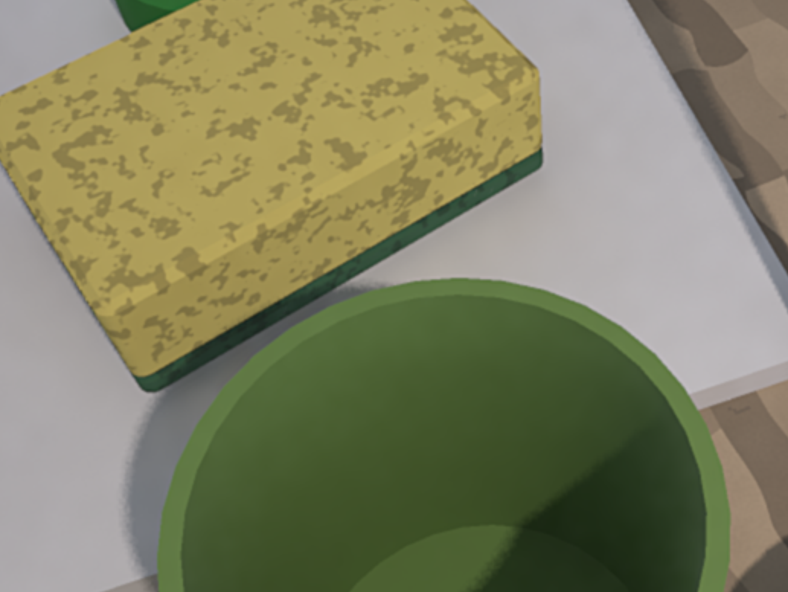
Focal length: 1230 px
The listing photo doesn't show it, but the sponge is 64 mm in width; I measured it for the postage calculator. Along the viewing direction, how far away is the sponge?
225 mm.
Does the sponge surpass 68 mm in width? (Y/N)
N.
